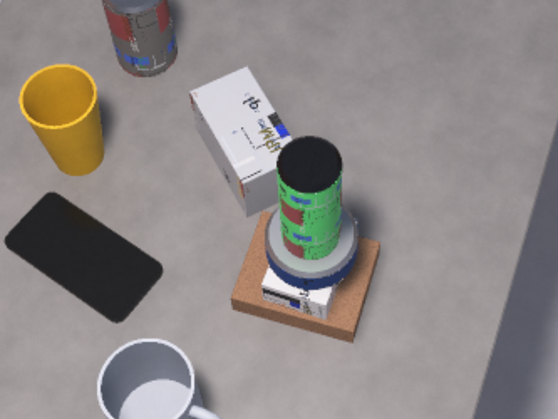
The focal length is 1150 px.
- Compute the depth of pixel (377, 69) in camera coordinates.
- In camera coordinates, pixel (377, 69) has a depth of 124.1 centimetres.
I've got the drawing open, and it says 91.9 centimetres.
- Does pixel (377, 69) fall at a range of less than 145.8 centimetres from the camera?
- yes
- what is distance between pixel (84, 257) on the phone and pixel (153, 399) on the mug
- The Euclidean distance from pixel (84, 257) on the phone to pixel (153, 399) on the mug measures 12 centimetres.
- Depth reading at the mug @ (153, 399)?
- The camera is separated from the mug @ (153, 399) by 79.7 centimetres.
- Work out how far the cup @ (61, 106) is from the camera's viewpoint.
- The z-distance from the camera to the cup @ (61, 106) is 86.5 centimetres.
